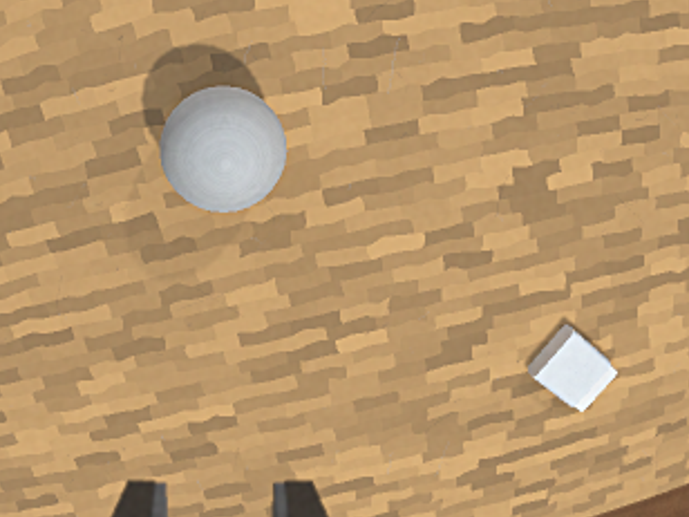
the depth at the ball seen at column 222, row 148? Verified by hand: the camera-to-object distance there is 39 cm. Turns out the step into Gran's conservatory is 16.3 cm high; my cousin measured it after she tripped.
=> 39 cm.
